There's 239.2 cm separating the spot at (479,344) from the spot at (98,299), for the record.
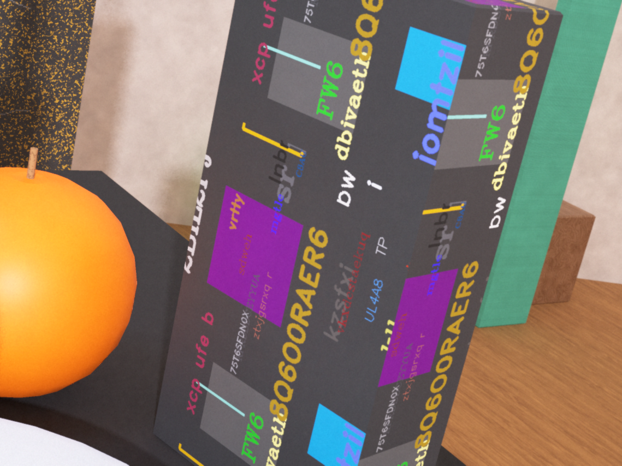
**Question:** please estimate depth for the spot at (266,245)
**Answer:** 36.3 cm

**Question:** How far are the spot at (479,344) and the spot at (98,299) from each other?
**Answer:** 239.2 cm

